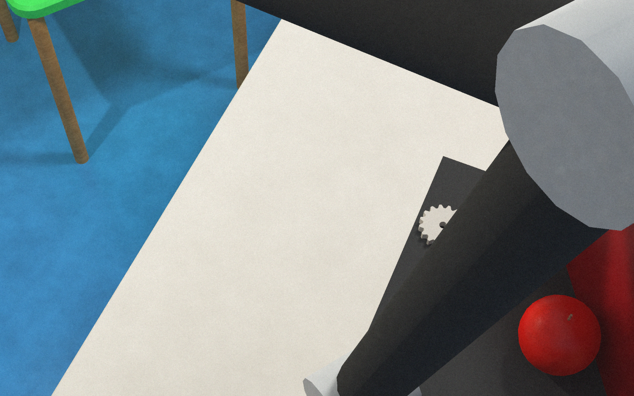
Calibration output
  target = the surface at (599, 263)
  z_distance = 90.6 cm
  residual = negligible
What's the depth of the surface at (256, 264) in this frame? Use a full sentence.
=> Along the camera's viewing axis, the surface at (256, 264) is 98.9 cm out.
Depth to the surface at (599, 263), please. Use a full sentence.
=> The camera sees the surface at (599, 263) at a depth of 90.6 cm.
